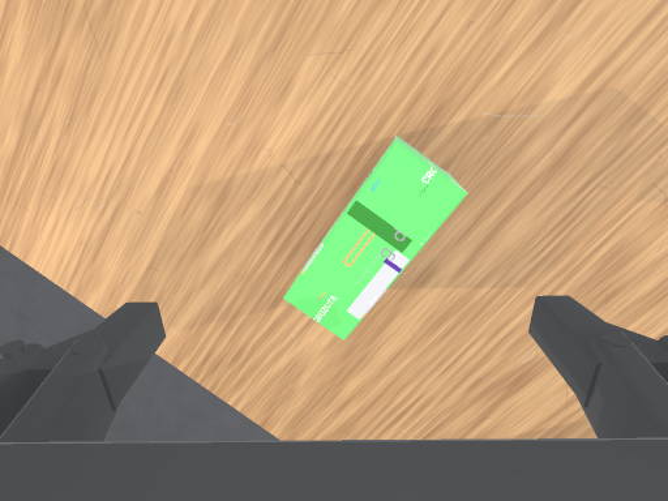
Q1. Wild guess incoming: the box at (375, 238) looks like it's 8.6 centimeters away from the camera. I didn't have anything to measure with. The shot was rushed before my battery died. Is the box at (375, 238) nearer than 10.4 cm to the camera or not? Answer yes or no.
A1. No

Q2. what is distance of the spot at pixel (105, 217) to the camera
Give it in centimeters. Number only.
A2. 20.9

